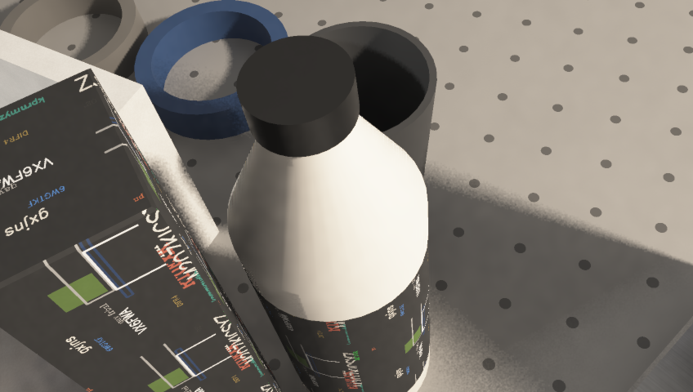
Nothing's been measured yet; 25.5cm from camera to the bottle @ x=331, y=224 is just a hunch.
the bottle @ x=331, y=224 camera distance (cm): 19
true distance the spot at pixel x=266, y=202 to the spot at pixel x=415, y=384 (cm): 15.2
